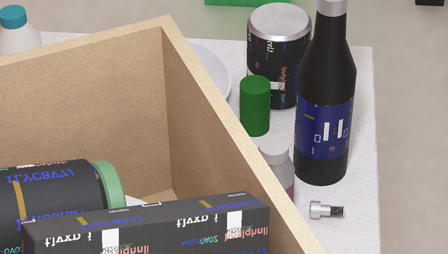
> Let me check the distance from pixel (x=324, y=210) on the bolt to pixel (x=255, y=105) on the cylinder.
15 cm
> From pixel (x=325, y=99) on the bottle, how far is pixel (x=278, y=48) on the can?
13.1 cm
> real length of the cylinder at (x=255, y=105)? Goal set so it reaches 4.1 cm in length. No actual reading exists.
7.2 cm
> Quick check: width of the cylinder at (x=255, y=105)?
3.3 cm
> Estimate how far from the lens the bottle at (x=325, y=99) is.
93.7 cm
